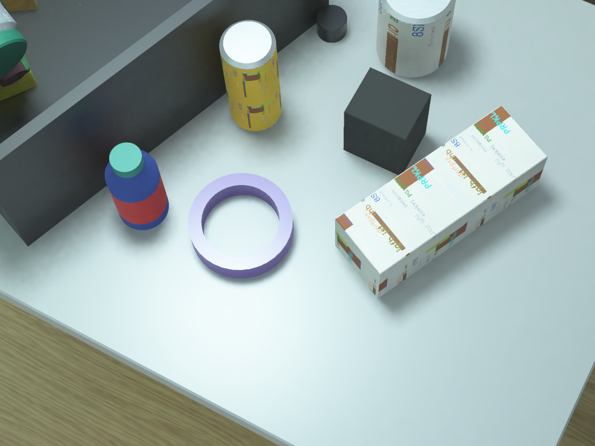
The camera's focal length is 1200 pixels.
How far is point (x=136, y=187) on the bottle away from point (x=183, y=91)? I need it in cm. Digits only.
12.4
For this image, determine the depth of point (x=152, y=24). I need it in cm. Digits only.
127.8
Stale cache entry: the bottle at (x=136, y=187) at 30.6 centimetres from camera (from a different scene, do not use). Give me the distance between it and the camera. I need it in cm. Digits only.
111
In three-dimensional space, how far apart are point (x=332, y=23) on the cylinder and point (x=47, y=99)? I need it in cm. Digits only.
30.6
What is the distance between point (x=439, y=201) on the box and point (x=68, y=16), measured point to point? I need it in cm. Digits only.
46
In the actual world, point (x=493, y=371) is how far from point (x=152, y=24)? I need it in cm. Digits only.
51
